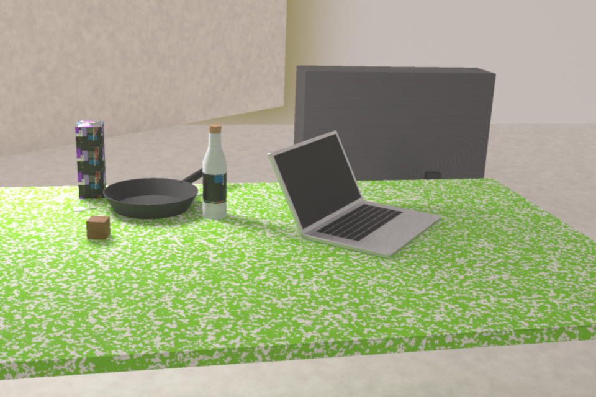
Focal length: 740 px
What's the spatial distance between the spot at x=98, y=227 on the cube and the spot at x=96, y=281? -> About 0.24 m.
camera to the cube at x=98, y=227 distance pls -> About 1.66 m.
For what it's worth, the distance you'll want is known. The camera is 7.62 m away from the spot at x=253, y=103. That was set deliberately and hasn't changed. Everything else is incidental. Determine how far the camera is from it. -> 7.62 m.
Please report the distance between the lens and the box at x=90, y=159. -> About 2.04 m.
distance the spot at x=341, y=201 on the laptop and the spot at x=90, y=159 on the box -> About 0.7 m.
